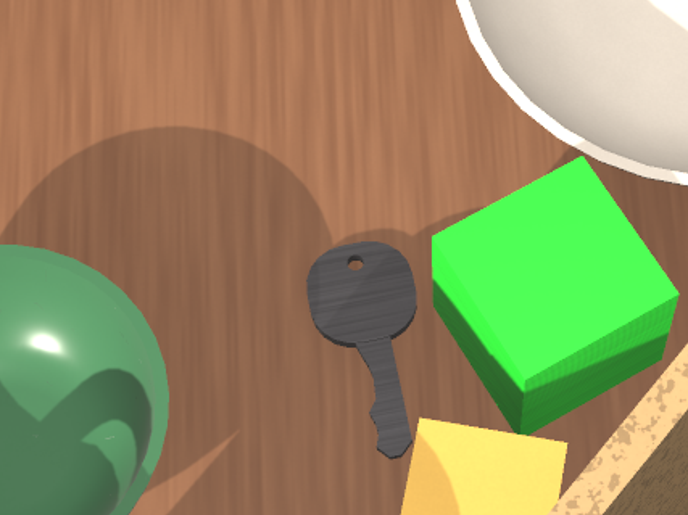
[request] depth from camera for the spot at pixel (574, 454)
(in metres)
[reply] about 0.458 m
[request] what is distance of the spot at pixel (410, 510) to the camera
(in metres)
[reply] about 0.415 m
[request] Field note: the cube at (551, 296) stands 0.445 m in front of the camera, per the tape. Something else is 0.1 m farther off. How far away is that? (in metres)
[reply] 0.545 m
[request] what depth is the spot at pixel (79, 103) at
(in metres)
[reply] about 0.518 m
